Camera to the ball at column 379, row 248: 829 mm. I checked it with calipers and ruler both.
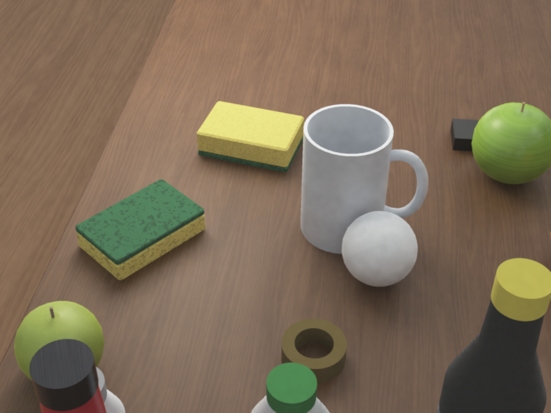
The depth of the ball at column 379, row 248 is 829 mm.
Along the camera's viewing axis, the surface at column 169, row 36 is 1279 mm out.
